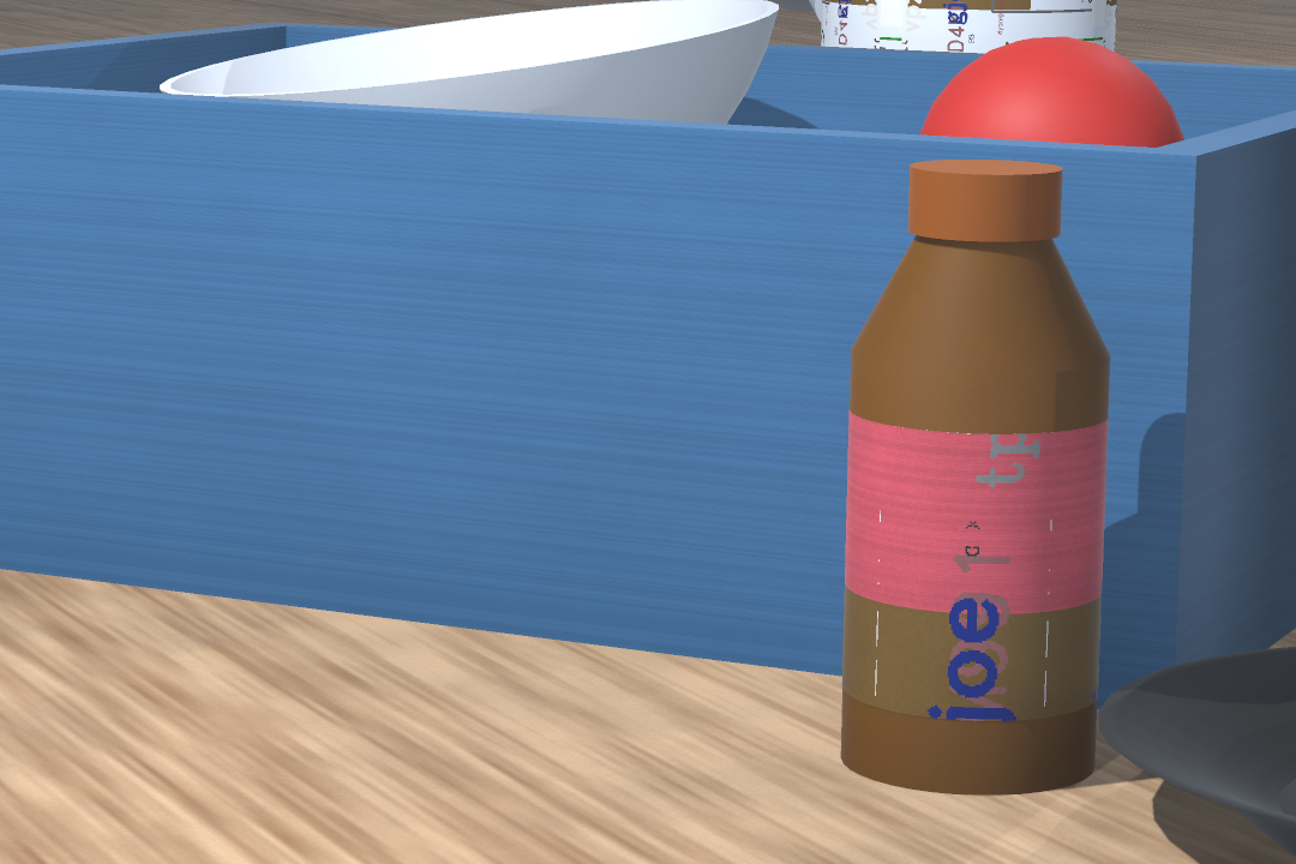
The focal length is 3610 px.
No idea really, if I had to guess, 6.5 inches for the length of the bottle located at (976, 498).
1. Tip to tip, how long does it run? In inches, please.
4.9
